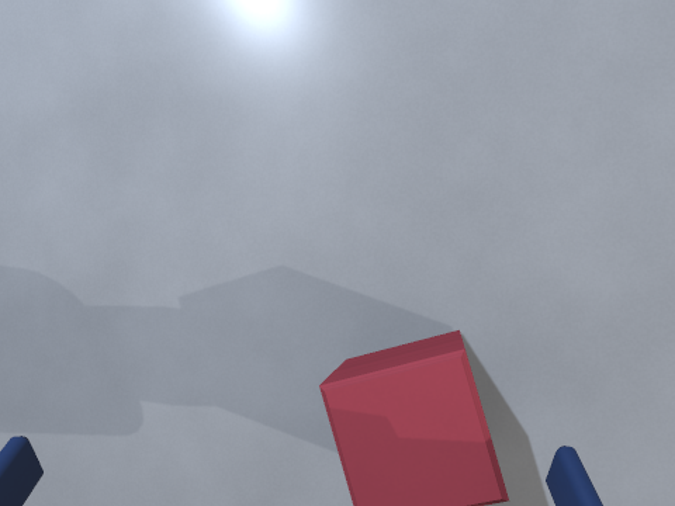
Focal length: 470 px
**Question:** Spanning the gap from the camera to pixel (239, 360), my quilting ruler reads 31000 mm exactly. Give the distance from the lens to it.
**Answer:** That 31000 mm doesn't fit this picture. I'd estimate 147 mm.

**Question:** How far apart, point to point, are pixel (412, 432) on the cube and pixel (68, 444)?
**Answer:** 125 mm.

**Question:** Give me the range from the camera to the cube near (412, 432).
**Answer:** 102 mm.

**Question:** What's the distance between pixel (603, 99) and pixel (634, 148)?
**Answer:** 15 mm.

